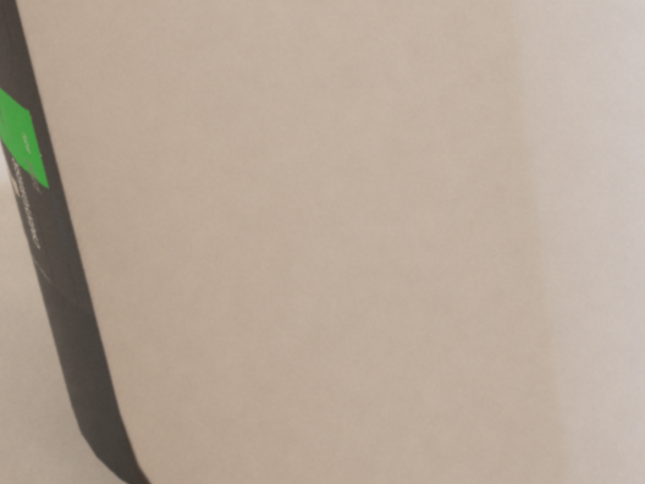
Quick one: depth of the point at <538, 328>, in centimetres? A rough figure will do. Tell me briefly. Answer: Around 26 centimeters.
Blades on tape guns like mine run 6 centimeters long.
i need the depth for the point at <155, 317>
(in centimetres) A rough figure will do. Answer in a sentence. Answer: I'd estimate 28 centimeters.
